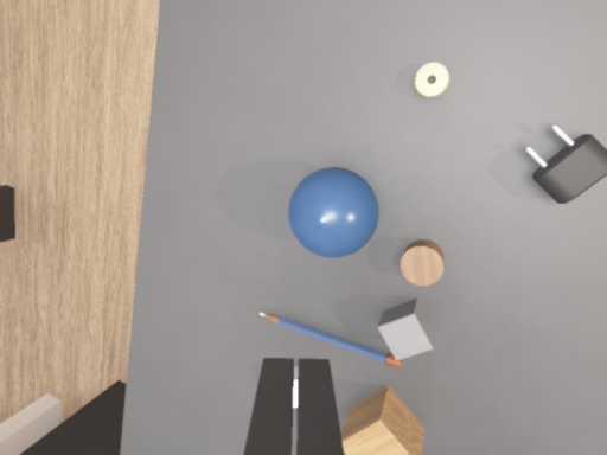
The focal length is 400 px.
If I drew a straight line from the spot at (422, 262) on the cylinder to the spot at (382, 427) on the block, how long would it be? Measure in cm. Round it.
Approx. 13 cm.

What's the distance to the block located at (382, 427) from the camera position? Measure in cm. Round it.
Approx. 31 cm.

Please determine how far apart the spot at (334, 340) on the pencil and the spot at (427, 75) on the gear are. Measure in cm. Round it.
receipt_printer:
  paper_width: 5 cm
Approx. 22 cm.

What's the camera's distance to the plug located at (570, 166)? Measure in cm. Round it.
Approx. 24 cm.

